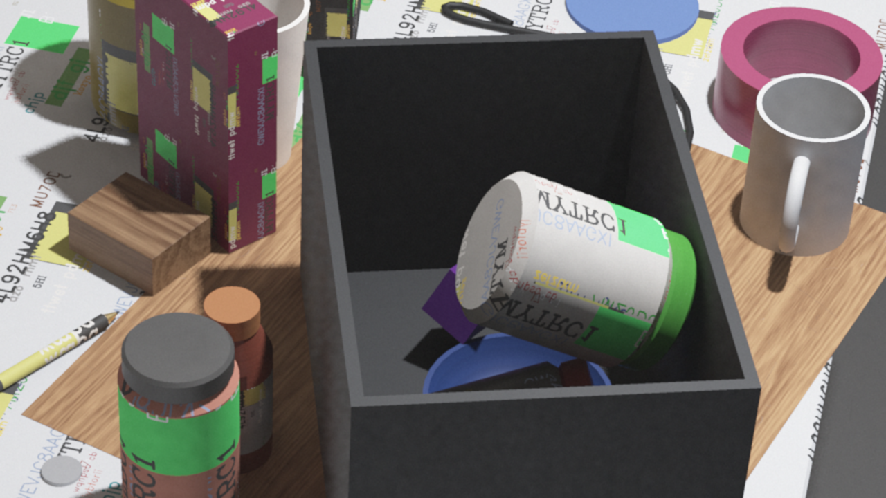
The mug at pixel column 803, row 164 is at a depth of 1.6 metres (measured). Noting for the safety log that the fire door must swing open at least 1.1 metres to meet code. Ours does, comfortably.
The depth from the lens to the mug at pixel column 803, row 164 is 1.6 metres.
